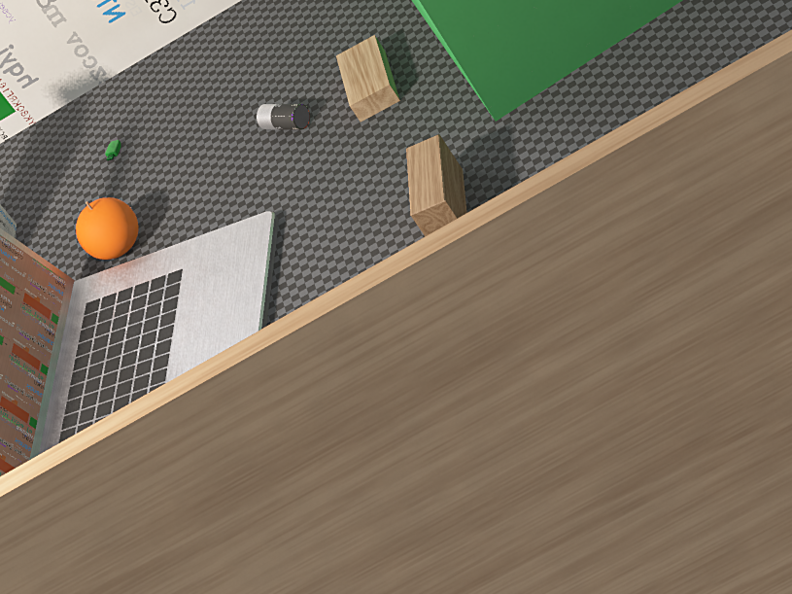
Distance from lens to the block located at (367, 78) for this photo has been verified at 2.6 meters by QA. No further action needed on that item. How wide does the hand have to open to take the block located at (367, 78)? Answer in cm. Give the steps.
Distance from the camera = 260.0 cm (as stated)
Opposite edges: (344, 85), (391, 71)
Apparent size = sqrt((391 - 344)^2 + (85 - 71)^2) = 49 px
Focal length ≈ 2330 px
Actual size = distance from the camera * apparent size / focal length = 260.0 * 49 / 2330 = 5.5 cm
